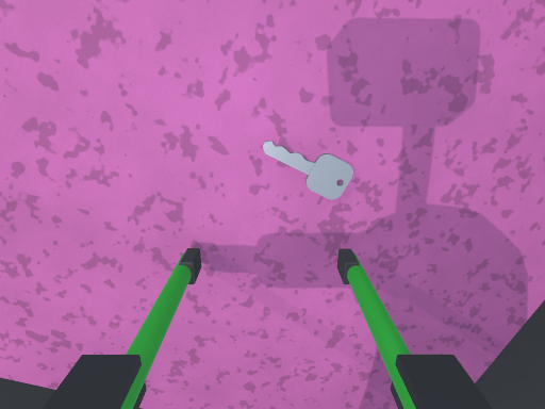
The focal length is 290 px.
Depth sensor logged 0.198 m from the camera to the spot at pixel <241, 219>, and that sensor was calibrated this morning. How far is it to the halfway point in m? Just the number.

0.099

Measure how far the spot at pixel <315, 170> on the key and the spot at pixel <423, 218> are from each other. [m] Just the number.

0.087

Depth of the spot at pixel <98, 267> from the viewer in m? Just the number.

0.205

